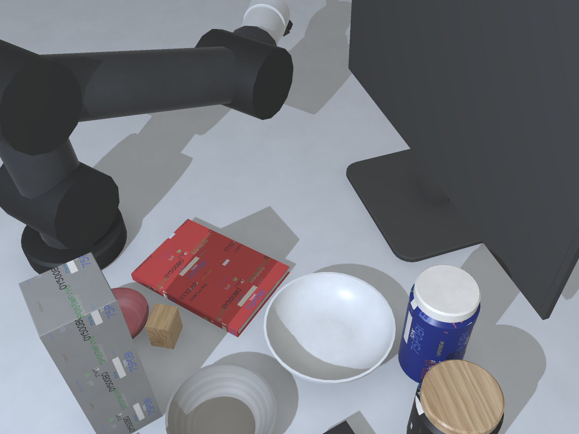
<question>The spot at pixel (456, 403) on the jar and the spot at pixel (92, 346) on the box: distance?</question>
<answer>344 mm</answer>
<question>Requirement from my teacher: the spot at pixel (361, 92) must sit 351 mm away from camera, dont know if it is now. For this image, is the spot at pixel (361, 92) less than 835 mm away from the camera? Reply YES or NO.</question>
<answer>NO</answer>
